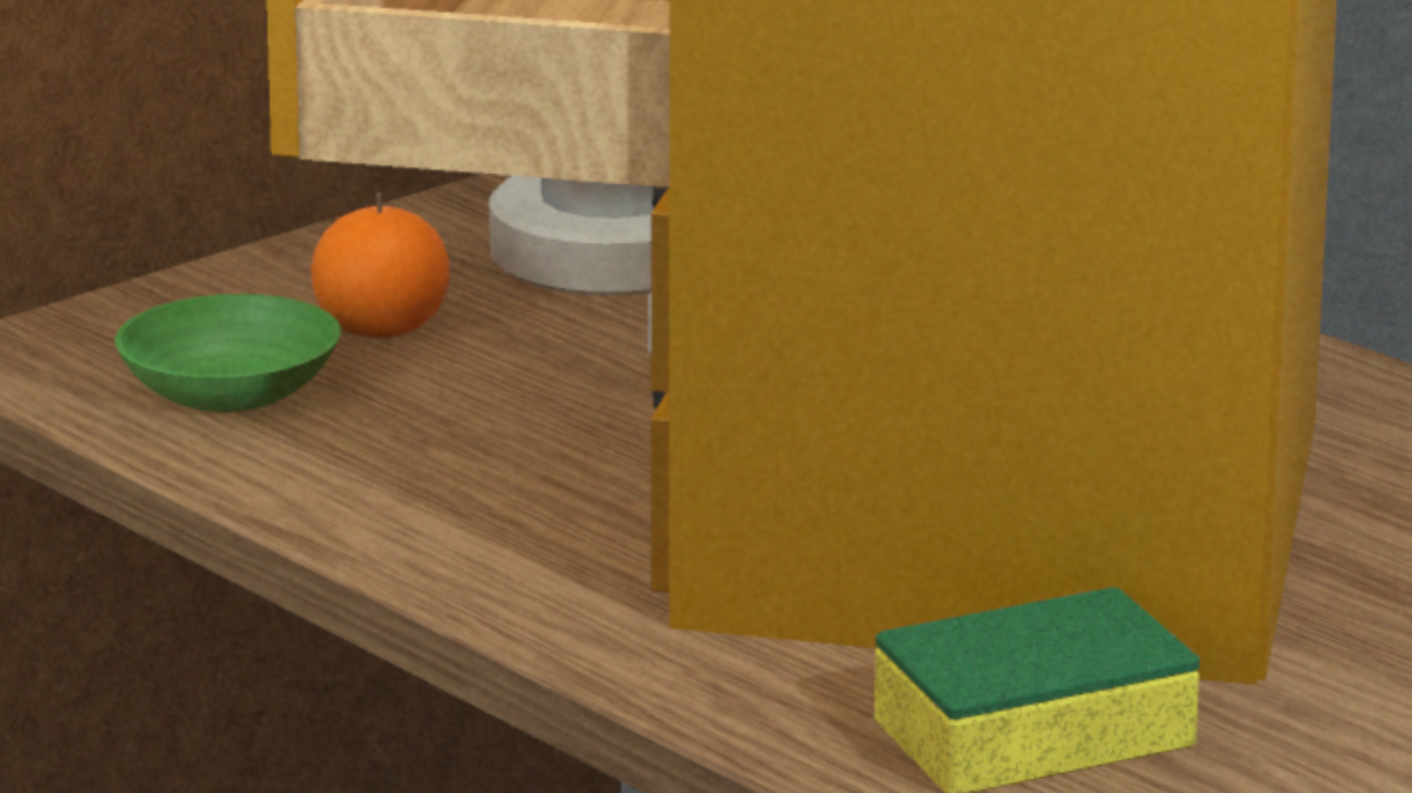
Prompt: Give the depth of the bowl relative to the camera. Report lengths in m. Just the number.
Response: 2.01

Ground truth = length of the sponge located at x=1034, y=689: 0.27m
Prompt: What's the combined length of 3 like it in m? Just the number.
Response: 0.81

